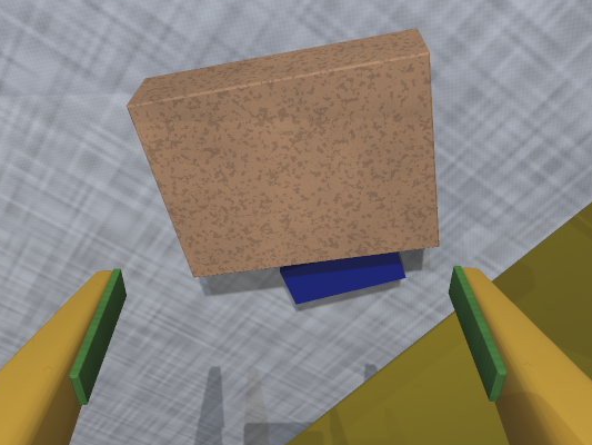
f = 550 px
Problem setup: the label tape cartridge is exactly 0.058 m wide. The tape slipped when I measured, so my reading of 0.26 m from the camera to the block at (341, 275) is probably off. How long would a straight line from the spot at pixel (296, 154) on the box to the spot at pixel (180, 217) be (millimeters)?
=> ~69 mm
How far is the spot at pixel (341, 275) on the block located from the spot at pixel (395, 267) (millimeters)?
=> ~31 mm
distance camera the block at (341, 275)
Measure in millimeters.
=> ~316 mm
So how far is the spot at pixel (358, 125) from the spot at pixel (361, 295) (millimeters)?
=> ~139 mm
